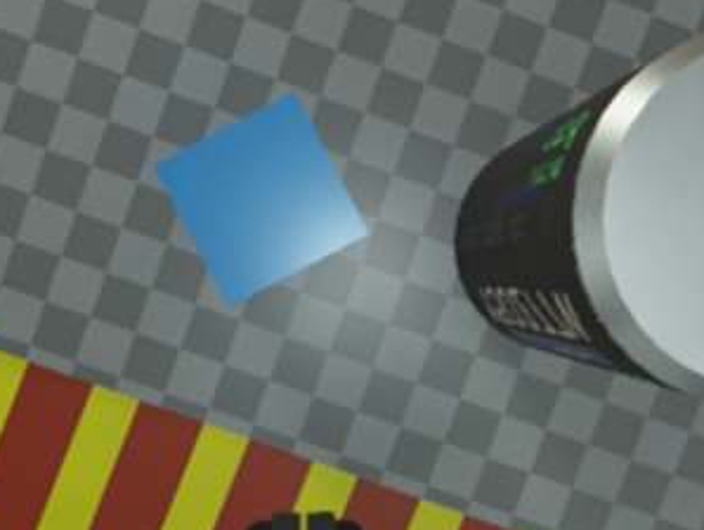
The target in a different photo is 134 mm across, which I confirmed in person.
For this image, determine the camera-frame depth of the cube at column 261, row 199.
It's 198 mm away.
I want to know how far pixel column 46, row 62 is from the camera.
The camera is 236 mm from pixel column 46, row 62.
